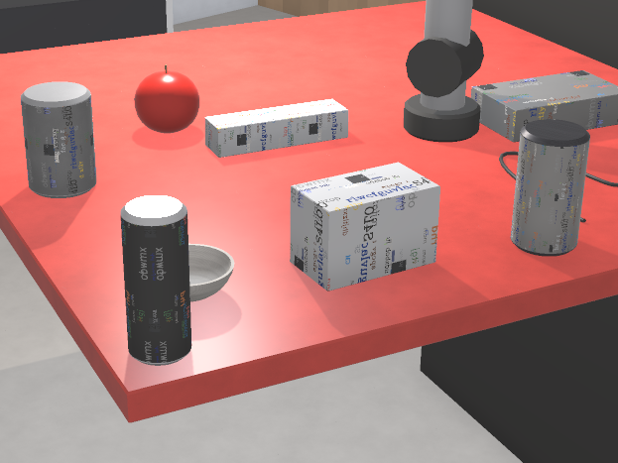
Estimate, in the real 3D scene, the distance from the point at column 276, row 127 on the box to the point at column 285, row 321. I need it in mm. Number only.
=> 417
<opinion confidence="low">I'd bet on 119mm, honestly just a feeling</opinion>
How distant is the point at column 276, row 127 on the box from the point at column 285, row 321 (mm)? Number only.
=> 417
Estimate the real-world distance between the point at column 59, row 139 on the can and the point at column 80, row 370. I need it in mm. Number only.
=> 1221
